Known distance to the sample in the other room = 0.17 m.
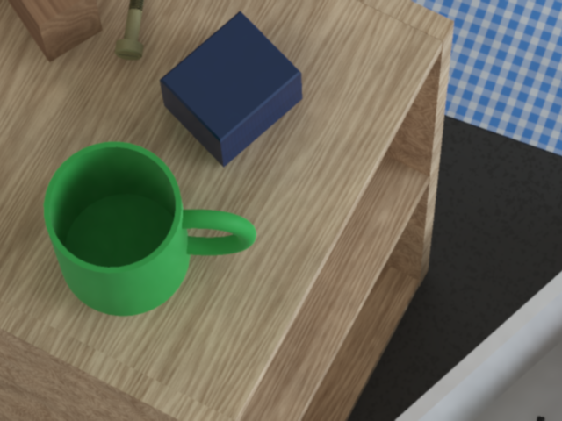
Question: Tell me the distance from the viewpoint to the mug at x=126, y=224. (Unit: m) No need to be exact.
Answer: 1.5 m

